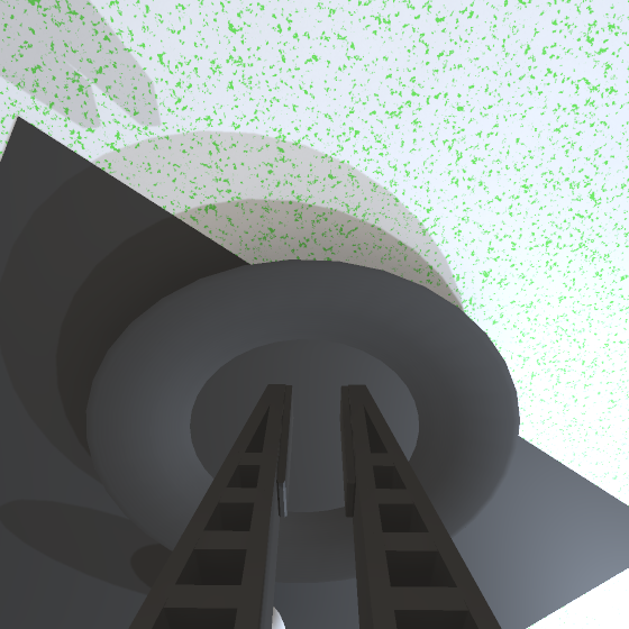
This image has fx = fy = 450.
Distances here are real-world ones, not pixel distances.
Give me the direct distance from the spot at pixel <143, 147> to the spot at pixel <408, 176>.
9.6 centimetres.
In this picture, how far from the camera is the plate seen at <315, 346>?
19.5 centimetres.
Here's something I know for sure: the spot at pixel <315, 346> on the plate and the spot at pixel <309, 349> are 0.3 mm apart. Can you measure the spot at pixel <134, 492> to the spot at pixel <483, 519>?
19.2 centimetres.
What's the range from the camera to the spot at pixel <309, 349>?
19.6 centimetres.
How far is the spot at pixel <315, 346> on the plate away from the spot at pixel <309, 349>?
Roughly 0.3 centimetres. The 0.3 mm figure must have the wrong number or unit.
